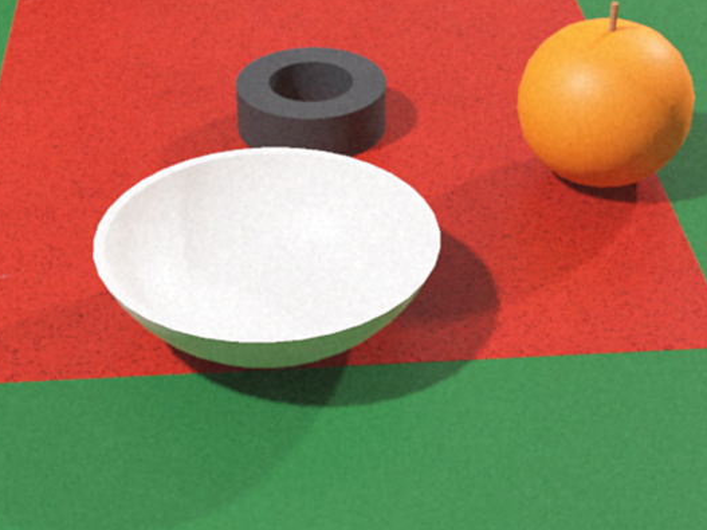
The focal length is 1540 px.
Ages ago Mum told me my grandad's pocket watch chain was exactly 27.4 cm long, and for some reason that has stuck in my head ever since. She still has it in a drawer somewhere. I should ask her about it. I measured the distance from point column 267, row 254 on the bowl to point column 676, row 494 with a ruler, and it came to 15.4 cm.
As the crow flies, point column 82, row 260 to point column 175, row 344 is 7.9 cm.
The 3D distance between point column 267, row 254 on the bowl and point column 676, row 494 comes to 15.4 cm.
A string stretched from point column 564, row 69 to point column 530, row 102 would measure 1.7 cm.
